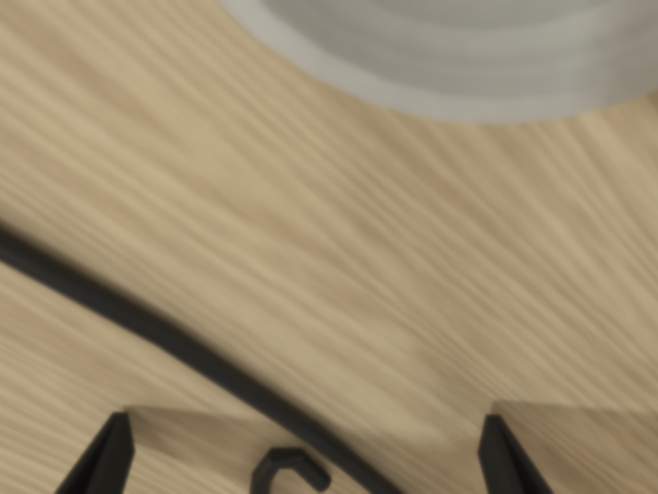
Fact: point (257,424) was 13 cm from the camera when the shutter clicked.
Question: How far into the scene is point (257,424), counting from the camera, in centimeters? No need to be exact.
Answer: 13 cm.

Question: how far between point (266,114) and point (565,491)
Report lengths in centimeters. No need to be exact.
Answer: 12 cm.

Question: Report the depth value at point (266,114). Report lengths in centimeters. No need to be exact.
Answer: 9 cm.

